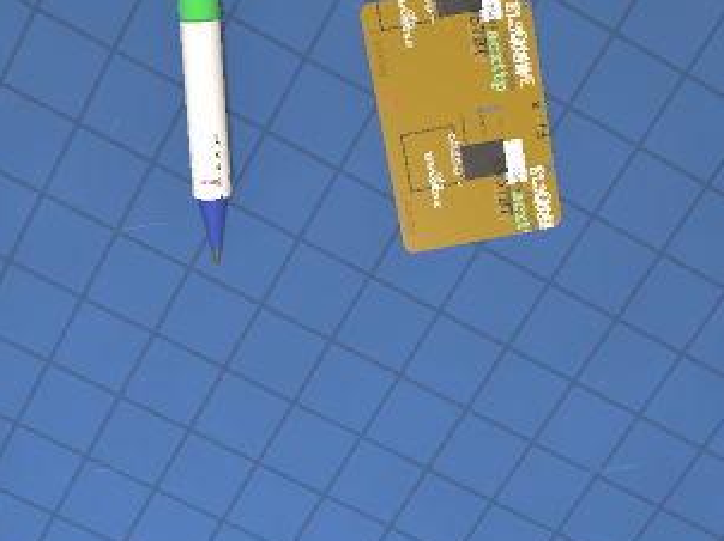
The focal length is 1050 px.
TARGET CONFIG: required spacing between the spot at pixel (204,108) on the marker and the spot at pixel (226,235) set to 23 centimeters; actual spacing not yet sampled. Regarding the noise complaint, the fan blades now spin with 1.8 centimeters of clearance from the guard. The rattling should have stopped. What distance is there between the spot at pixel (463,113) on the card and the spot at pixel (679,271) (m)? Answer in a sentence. In the real scene, the spot at pixel (463,113) on the card and the spot at pixel (679,271) are separated by 0.095 meters, point to point.
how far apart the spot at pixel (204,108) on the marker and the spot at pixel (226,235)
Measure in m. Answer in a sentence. The spot at pixel (204,108) on the marker and the spot at pixel (226,235) are 0.049 meters apart.
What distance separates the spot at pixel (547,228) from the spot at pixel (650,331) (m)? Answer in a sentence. Measured point to point, the spot at pixel (547,228) and the spot at pixel (650,331) are 0.054 meters apart.
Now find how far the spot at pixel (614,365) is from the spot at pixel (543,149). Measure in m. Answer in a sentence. Between the spot at pixel (543,149) and the spot at pixel (614,365), the distance is 0.084 meters.
